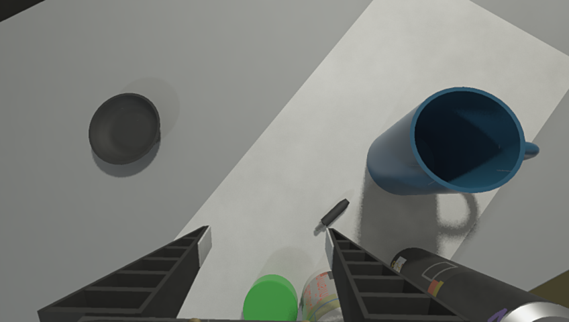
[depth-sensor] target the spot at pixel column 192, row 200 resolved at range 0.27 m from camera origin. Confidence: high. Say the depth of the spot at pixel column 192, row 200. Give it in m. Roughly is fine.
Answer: The camera sees the spot at pixel column 192, row 200 at a depth of 0.27 m.
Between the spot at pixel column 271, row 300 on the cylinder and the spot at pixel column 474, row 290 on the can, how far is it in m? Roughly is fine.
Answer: The direct distance between the spot at pixel column 474, row 290 on the can and the spot at pixel column 271, row 300 on the cylinder works out to 0.17 m.
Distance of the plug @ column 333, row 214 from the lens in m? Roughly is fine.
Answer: Seen from the camera, the plug @ column 333, row 214 lies at a depth of 0.25 m.
